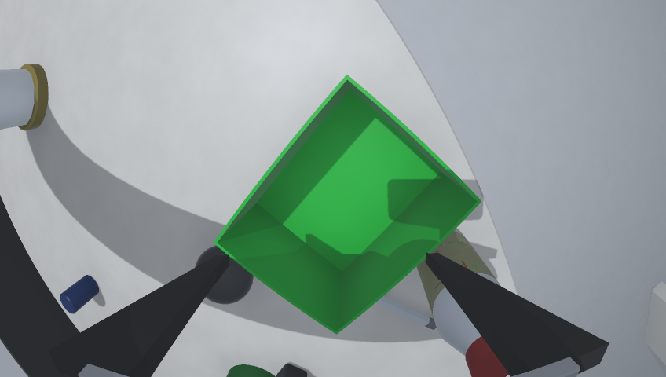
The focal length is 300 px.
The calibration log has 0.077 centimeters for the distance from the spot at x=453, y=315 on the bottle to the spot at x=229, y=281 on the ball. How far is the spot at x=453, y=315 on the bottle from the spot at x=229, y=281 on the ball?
That 0.077 centimeters doesn't fit this picture. I'd estimate 17.2 centimeters.
